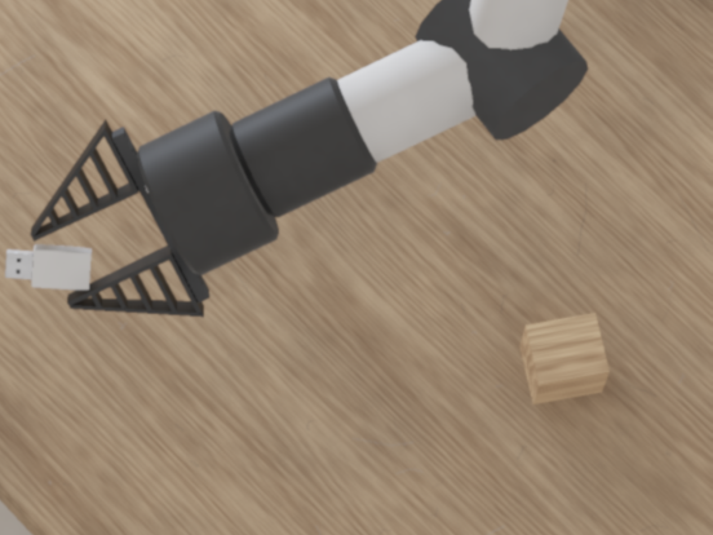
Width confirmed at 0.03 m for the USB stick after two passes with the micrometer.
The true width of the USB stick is 0.03 m.
